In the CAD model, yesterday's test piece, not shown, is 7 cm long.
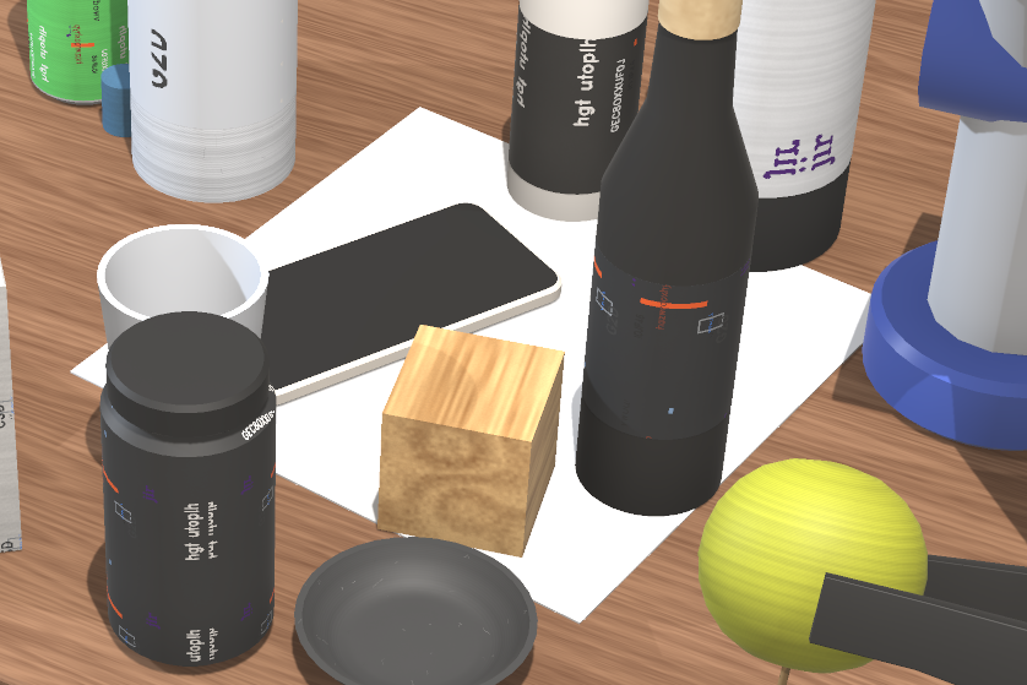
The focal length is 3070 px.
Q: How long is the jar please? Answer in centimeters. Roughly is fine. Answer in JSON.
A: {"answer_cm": 14}
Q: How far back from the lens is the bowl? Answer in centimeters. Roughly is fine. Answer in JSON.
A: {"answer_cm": 118}
